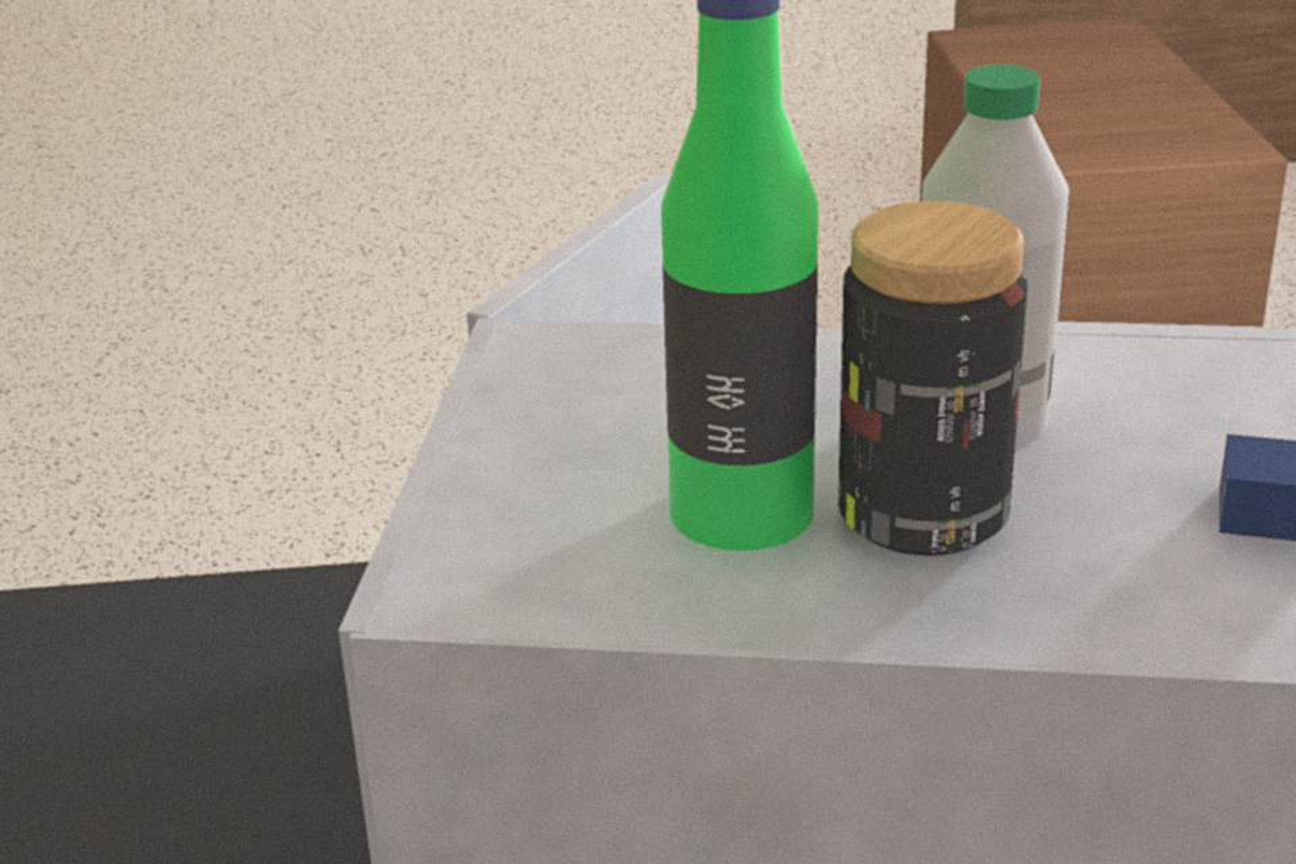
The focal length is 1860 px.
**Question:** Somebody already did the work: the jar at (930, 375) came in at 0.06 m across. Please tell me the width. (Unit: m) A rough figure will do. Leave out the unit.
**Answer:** 0.06

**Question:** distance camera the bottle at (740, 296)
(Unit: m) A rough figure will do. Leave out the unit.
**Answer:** 0.61

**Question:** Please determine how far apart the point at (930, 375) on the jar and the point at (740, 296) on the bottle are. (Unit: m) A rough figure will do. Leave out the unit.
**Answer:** 0.07

